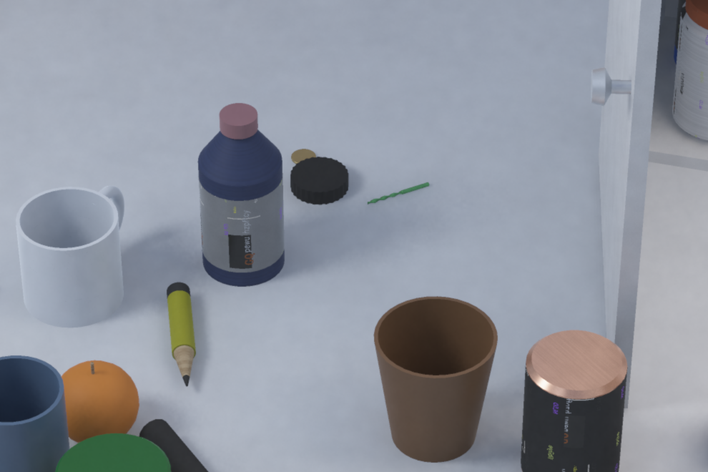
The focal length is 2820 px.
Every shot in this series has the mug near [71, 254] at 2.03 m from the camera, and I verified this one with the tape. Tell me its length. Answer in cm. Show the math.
Depth ≈ 203.0 cm (as stated)
Opposite edges: (69, 186), (73, 327)
Size in the image = √((73 − 69)² + (327 − 186)²) = 141 px
True size = depth × size in the image ÷ focal length = 203.0 × 141 ÷ 2820 = 10.2 cm
